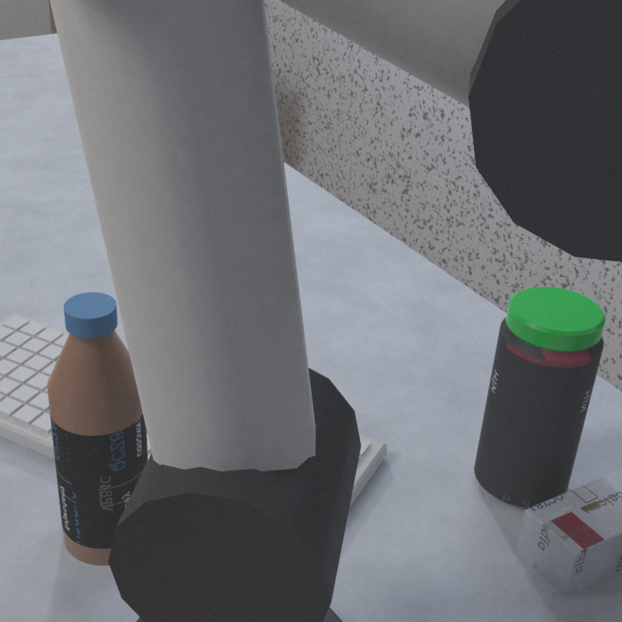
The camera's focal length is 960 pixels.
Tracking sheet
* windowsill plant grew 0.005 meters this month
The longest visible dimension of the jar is 0.152 meters.
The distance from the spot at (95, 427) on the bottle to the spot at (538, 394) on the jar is 0.281 meters.
